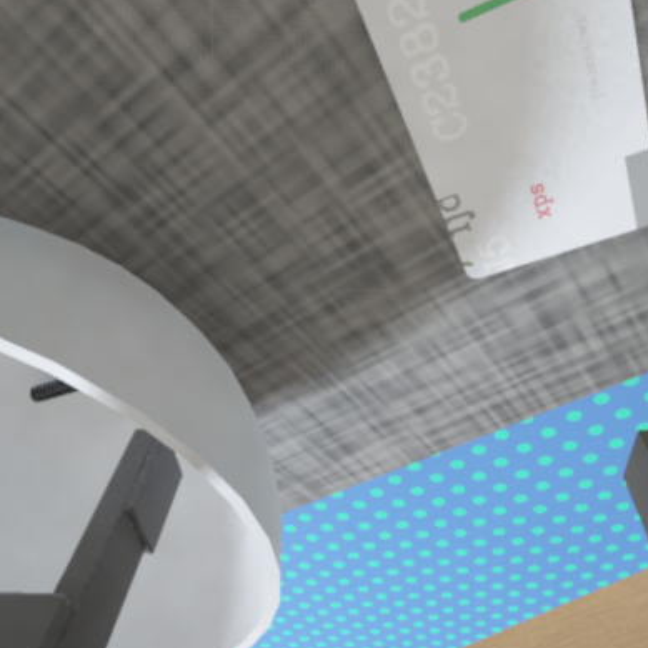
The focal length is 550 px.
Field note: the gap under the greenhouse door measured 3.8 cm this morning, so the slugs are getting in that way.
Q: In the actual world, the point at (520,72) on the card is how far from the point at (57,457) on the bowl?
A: Approximately 20.9 cm
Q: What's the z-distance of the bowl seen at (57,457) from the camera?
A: Approximately 22.4 cm
